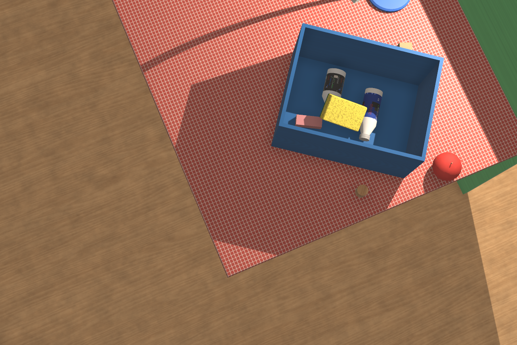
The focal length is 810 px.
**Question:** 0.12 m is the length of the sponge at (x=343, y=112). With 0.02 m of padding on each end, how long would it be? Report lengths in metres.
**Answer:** 0.16

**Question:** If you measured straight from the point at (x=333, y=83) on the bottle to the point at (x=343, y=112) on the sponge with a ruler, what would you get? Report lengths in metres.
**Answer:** 0.1

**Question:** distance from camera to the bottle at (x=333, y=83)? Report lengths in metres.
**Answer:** 2.31

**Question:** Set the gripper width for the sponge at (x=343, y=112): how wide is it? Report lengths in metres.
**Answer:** 0.07

